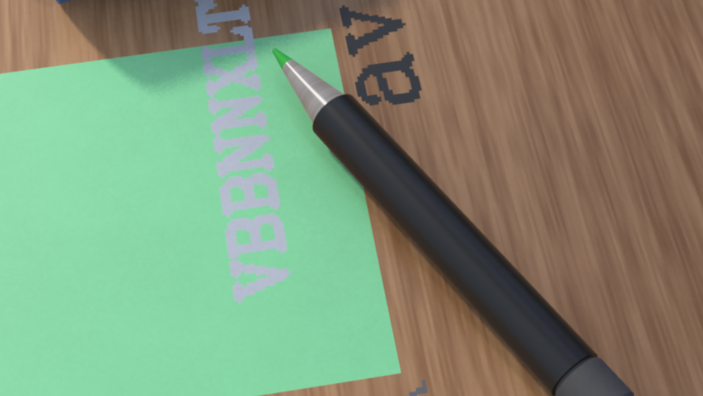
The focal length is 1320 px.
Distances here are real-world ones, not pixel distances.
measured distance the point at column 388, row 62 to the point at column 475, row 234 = 1.9 in
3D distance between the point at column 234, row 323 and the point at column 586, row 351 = 2.4 in
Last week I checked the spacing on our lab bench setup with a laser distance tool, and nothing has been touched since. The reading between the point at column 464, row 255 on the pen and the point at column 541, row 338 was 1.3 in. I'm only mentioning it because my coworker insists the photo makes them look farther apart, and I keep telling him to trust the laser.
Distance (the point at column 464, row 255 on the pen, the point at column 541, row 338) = 1.3 in
